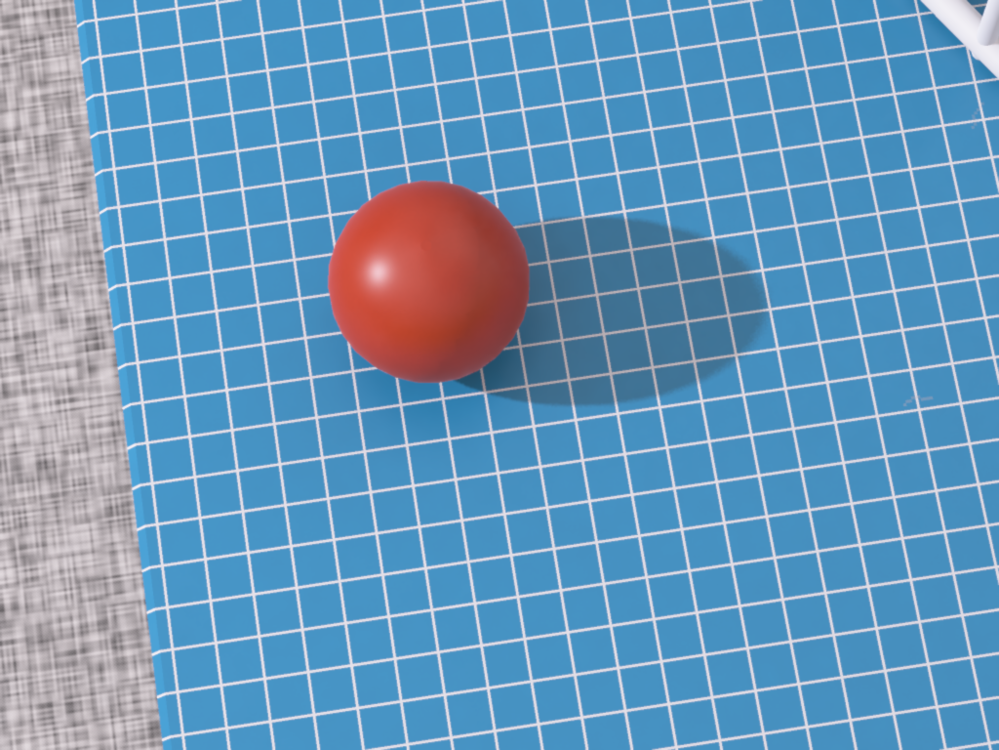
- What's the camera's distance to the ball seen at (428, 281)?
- 59.4 cm.
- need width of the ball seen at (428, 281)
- 4.2 cm.
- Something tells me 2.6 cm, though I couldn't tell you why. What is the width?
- 4.2 cm.
